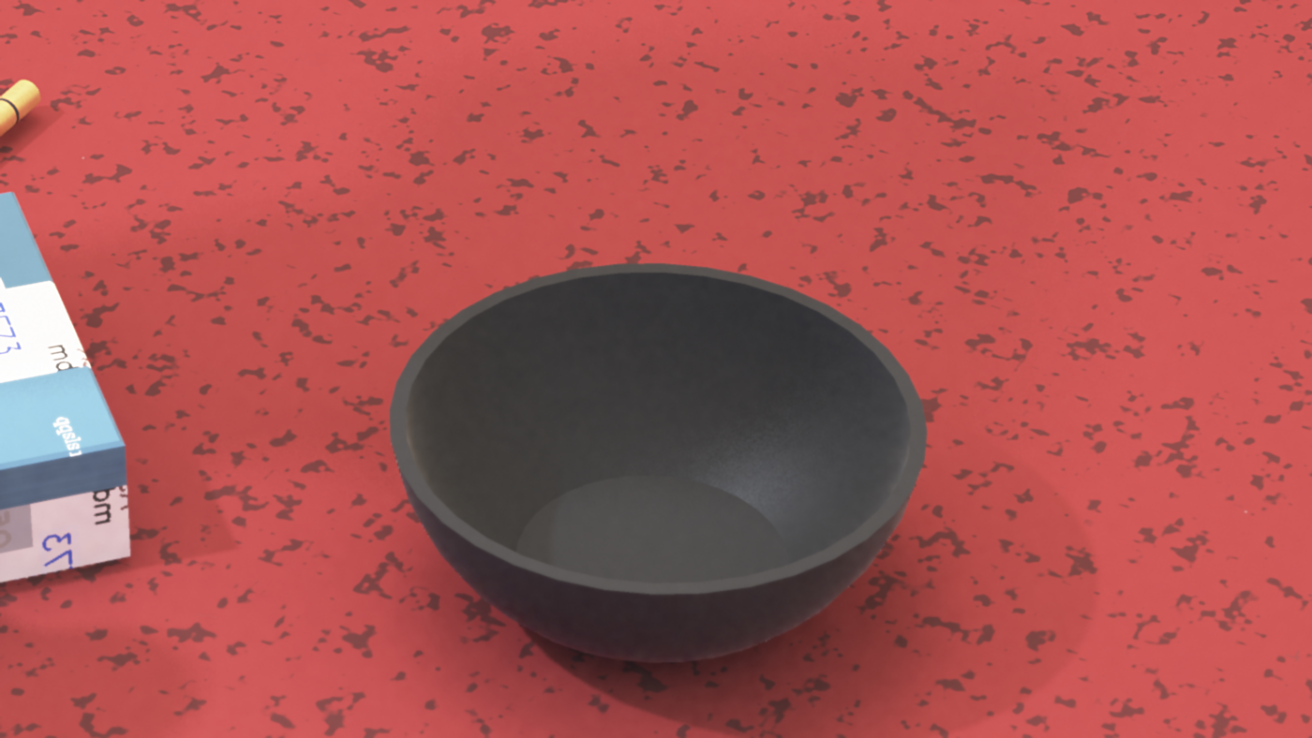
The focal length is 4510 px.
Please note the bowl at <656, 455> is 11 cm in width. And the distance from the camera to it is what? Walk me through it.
Real span ≈ 11.0 cm (your figure)
Endpoints: (396, 462), (923, 462)
Apparent span = 923 − 396 = 527 px
Depth = focal length × real span / apparent span = 4510 × 11.0 / 527 = 94.1 cm
